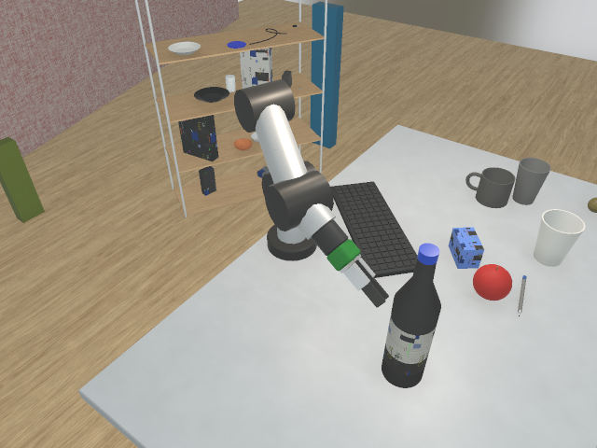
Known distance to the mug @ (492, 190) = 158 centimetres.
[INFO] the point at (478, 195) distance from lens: 163.8 centimetres
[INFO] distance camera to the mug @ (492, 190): 158 centimetres
